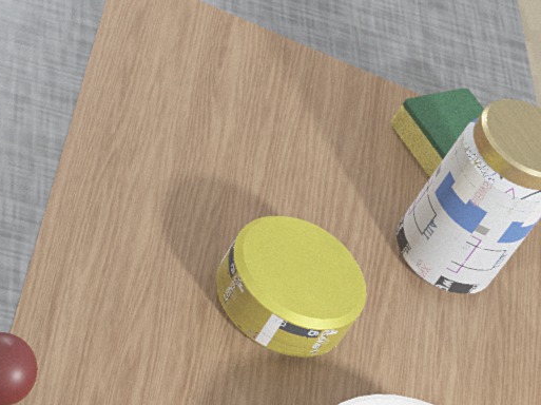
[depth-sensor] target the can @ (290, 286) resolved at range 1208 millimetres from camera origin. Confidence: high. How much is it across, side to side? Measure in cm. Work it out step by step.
Depth ≈ 120.8 cm (your figure)
Opposite edges: (231, 246), (350, 326)
Size in pixels = √((350 - 231)² + (326 - 246)²) = 143 px
Focal length ≈ 2080 px
Physical size = depth × size in pixels / focal length = 120.8 × 143 / 2080 = 8.3 cm
